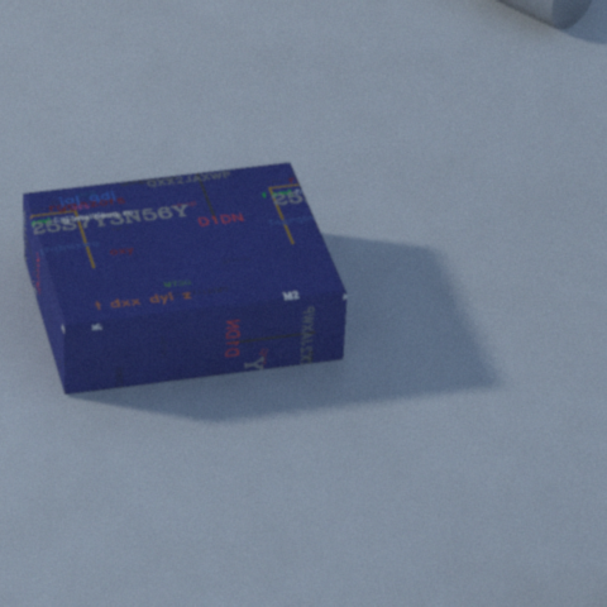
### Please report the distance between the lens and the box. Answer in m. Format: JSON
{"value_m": 0.898}

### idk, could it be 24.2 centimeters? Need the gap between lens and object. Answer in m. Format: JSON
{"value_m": 0.898}

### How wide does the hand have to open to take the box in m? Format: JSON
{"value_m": 0.092}

